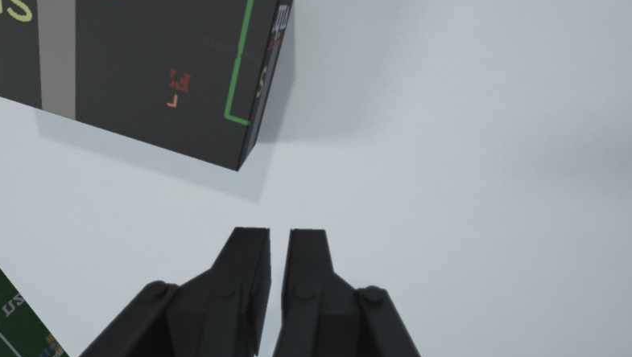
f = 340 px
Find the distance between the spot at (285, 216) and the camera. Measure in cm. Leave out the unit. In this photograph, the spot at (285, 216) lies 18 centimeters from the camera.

18

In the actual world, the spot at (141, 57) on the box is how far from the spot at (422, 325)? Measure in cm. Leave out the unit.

20.4

